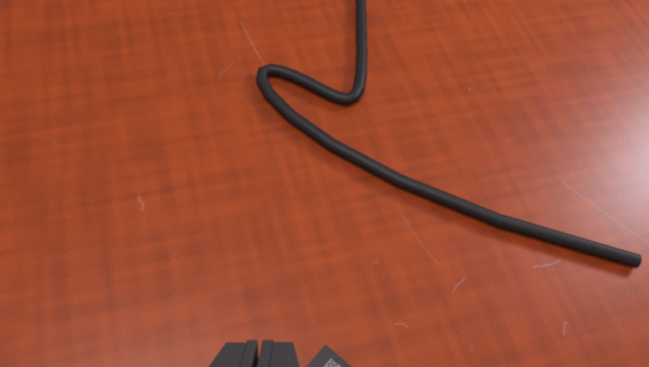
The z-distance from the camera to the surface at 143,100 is 22.5 centimetres.
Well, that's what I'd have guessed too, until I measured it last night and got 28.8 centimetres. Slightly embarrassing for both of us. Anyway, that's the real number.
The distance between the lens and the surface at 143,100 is 28.8 centimetres.
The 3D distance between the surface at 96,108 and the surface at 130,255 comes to 8.2 centimetres.
